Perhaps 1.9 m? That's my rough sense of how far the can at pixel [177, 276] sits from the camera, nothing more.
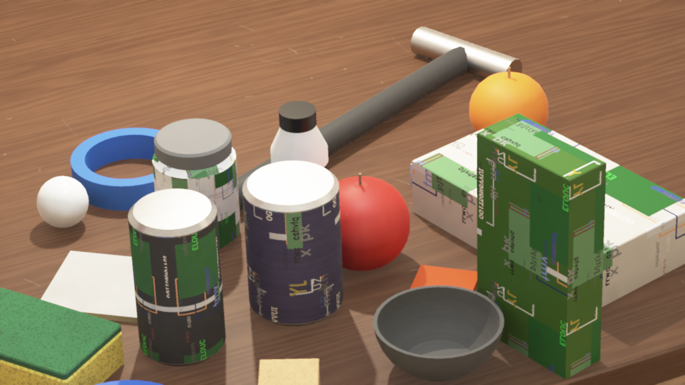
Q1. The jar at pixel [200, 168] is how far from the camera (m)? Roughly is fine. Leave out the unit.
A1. 1.8

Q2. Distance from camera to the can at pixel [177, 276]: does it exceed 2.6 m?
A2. No.

